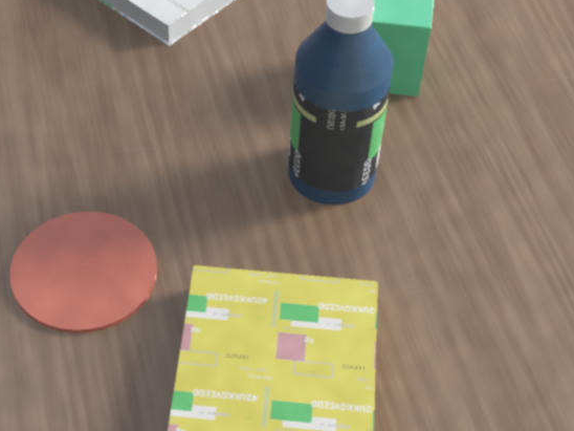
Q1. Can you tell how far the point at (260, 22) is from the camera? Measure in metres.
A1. Roughly 0.939 meters

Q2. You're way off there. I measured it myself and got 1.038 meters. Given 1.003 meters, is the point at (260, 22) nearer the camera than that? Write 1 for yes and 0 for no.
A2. 0

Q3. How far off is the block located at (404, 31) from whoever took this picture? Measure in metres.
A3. Roughly 0.928 meters

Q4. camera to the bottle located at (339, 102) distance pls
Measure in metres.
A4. Roughly 0.811 meters

